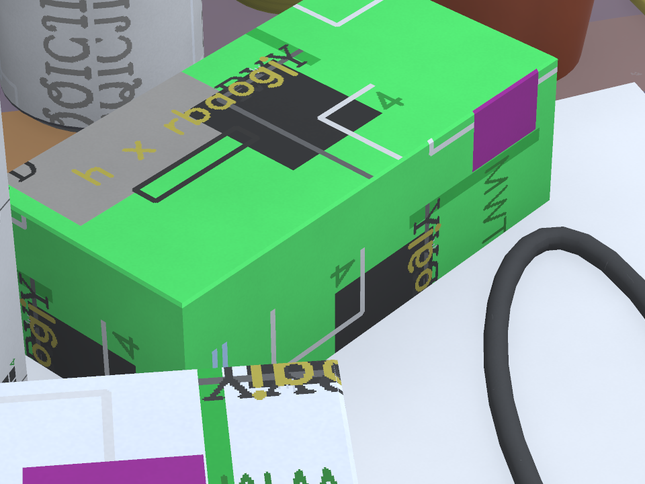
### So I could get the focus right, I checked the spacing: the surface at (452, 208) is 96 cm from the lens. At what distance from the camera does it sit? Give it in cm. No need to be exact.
The distance from the camera to the surface at (452, 208) is 96 cm.

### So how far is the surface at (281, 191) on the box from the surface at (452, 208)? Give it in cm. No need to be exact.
The distance from the surface at (281, 191) on the box to the surface at (452, 208) is 8 cm.

